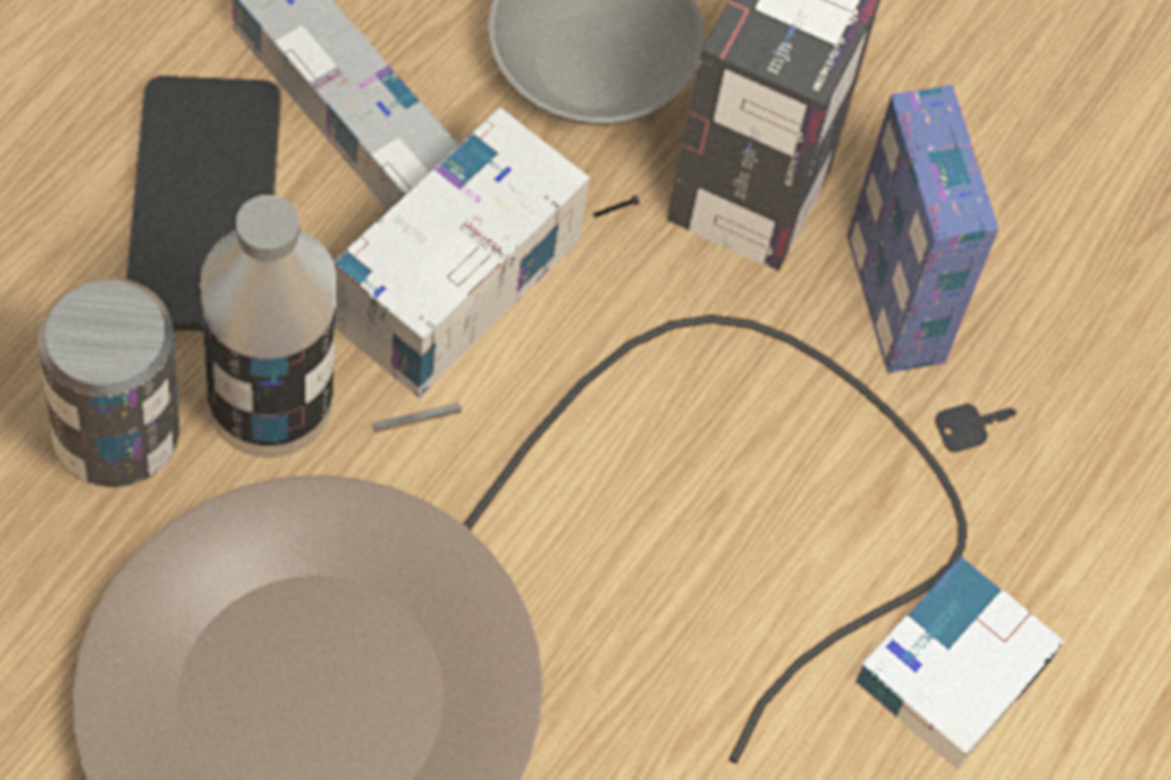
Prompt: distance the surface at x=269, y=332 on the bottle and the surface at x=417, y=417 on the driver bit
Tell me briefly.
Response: Around 0.16 metres, point to point.

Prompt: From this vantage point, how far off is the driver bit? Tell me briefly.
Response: 1.7 metres from the camera.

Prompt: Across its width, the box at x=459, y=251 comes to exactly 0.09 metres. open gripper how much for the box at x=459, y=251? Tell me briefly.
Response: No need to estimate: it's 0.09 metres.

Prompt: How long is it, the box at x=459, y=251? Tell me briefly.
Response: It's 0.16 metres long.

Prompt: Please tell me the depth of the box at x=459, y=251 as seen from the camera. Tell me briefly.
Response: That's 1.74 metres.

